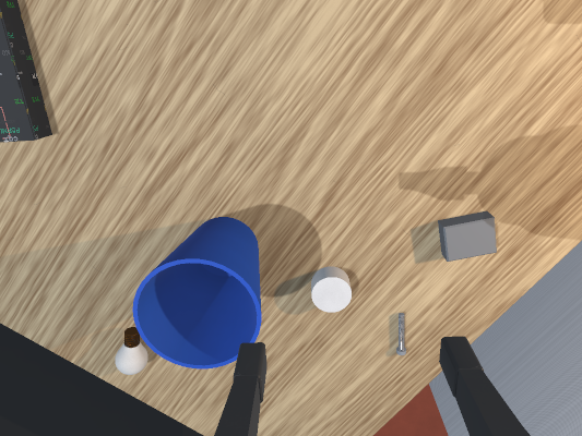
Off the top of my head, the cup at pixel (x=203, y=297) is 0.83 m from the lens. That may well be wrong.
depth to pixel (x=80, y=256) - 0.416 m
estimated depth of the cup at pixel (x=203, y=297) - 0.382 m
